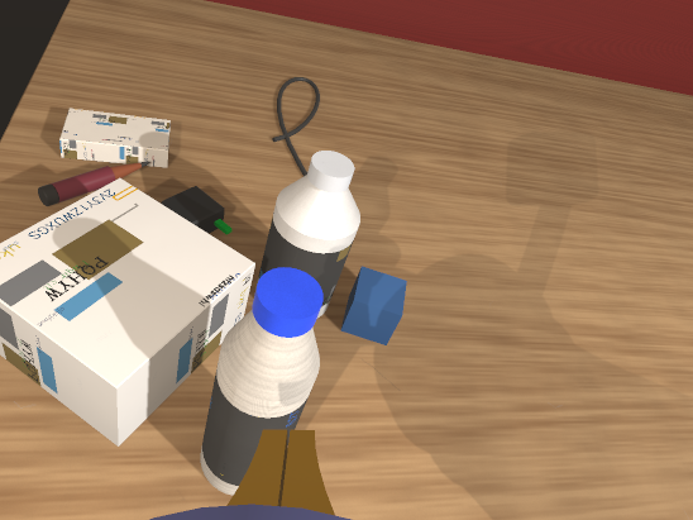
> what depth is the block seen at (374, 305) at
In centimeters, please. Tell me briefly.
About 42 cm.
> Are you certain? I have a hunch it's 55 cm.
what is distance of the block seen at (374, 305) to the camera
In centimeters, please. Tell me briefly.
Estimated at 42 cm.
